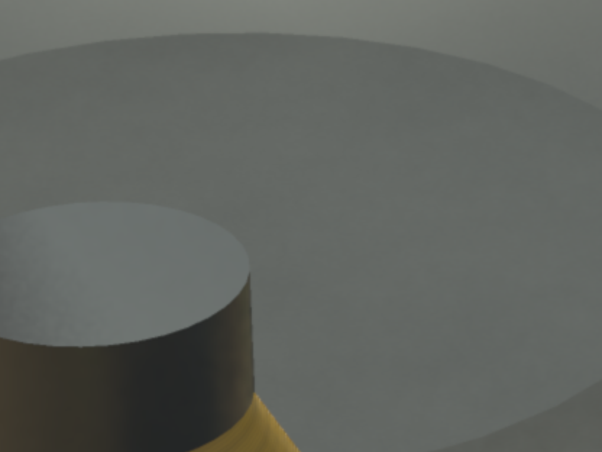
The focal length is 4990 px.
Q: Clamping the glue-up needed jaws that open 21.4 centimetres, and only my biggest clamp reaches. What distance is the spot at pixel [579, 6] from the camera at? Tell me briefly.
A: Measured from the camera, the spot at pixel [579, 6] is 76.3 centimetres away.
